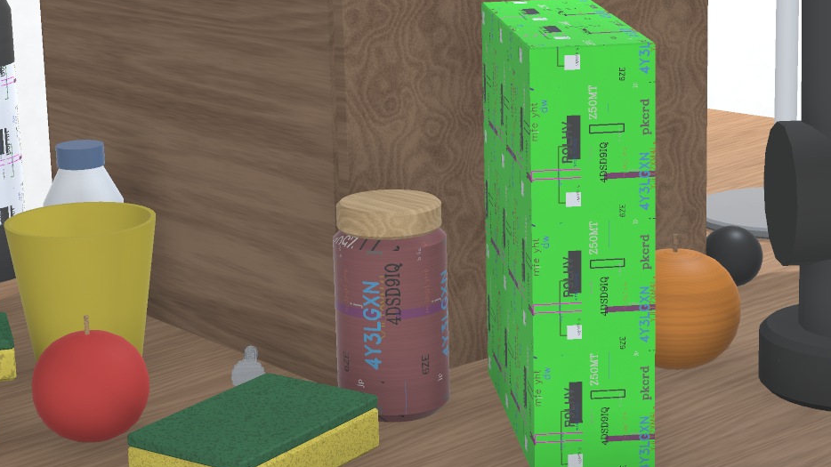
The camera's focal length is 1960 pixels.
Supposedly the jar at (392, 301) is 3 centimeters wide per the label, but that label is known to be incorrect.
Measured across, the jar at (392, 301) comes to 6 centimeters.
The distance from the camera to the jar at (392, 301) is 102.8 centimeters.
